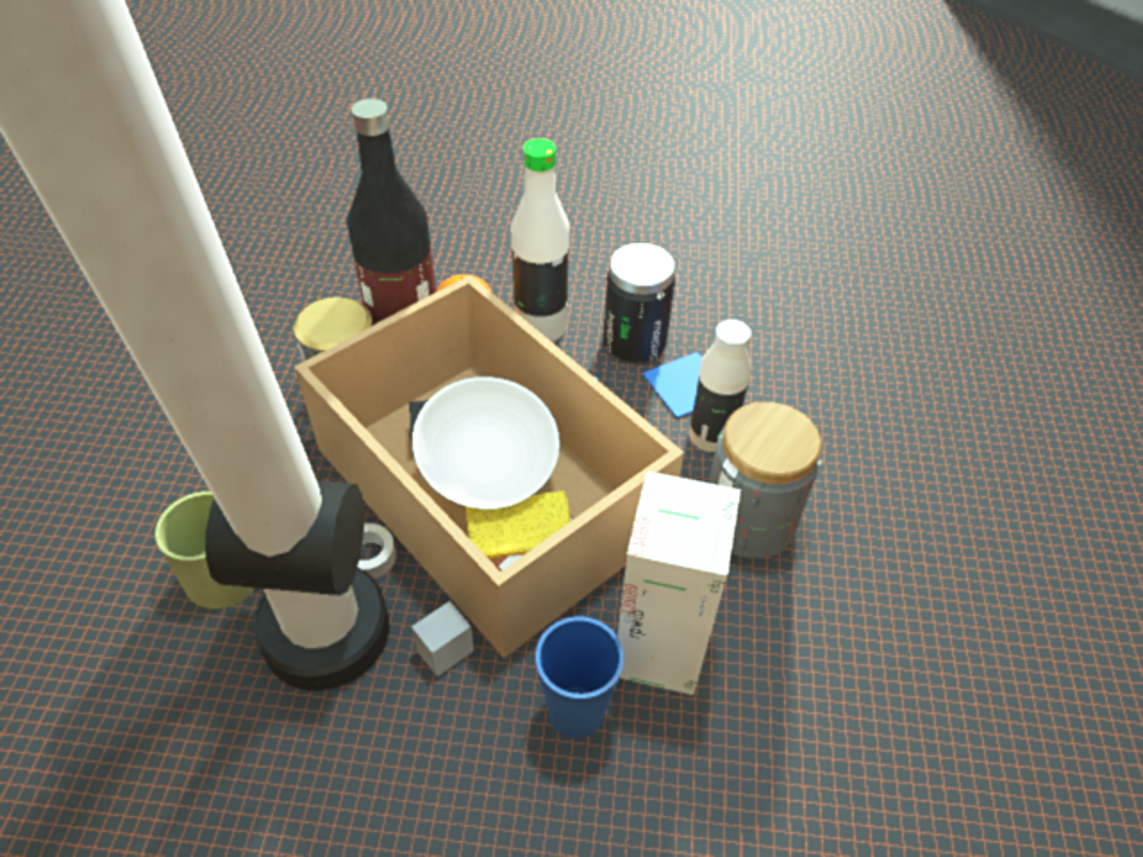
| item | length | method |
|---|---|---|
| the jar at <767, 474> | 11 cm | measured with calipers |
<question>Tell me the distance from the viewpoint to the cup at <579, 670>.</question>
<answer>58.5 cm.</answer>
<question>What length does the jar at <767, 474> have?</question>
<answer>11 cm.</answer>
